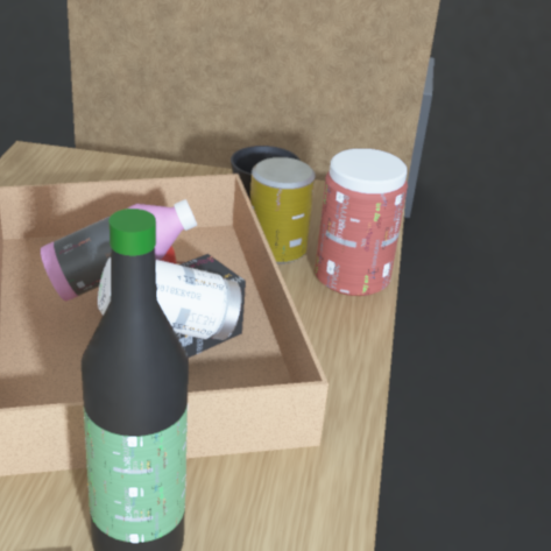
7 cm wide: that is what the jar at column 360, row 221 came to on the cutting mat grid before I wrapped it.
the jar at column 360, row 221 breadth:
7 cm
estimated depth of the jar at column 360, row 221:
78 cm
